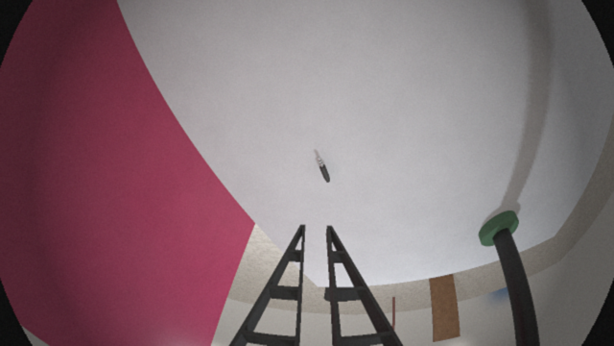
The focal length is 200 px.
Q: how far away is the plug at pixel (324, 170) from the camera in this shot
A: Around 231 mm
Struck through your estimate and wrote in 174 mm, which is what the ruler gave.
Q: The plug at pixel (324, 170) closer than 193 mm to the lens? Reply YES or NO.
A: YES
